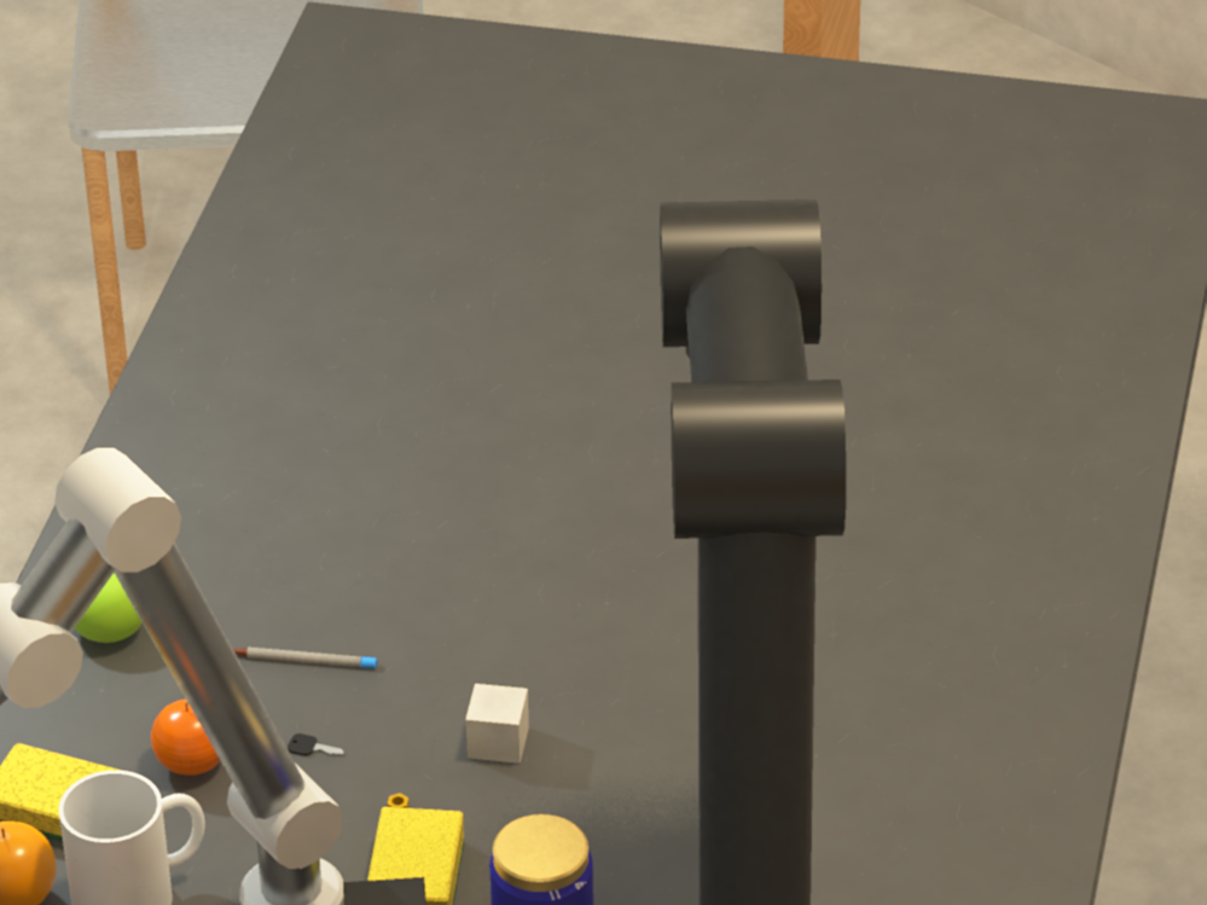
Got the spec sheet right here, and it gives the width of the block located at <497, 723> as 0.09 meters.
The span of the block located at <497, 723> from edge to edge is 0.09 meters.
